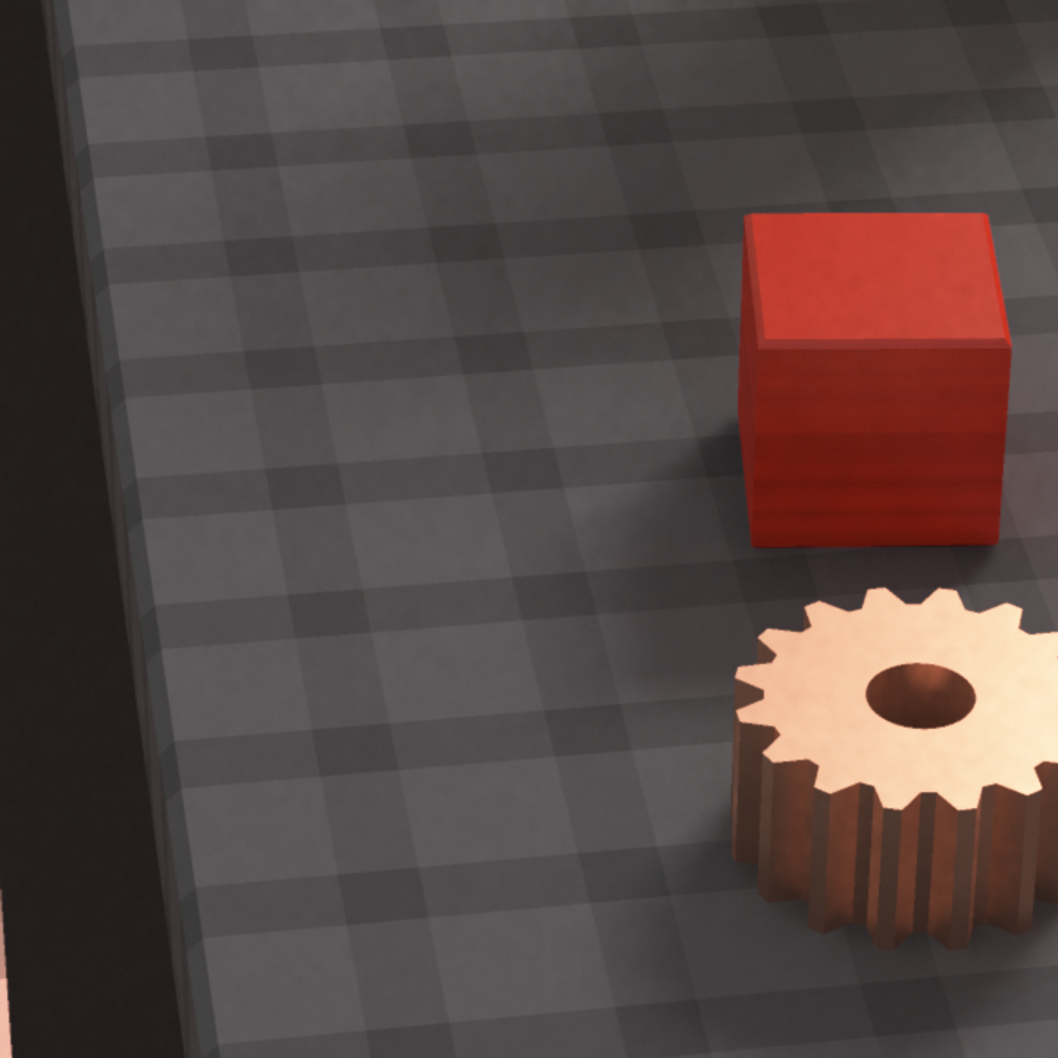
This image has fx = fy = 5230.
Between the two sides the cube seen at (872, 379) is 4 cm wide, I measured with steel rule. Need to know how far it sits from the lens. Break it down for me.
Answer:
Actual size = 4.0 cm (from the question)
Edges: (738, 380), (1008, 380)
Size in pixels = 1008 - 738 = 270 px
Depth = focal length × actual size / size in pixels = 5230 × 4.0 / 270 = 77.5 cm
